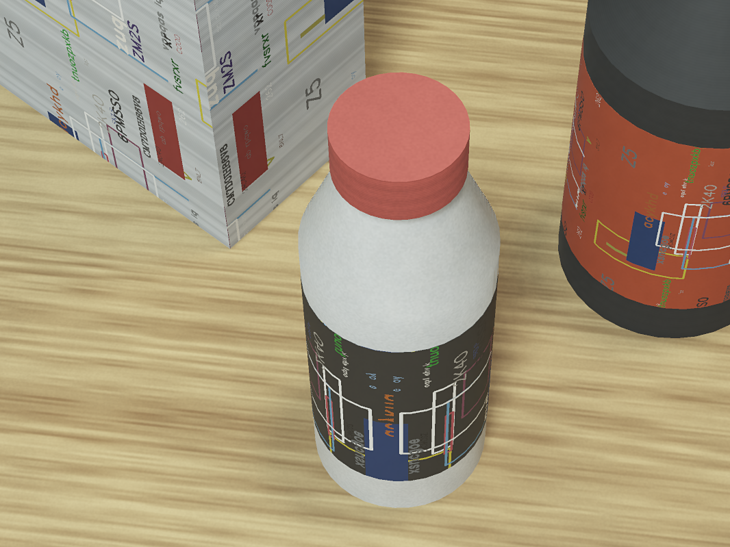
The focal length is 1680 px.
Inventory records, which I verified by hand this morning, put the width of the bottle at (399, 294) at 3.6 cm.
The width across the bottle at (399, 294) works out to 3.6 cm.
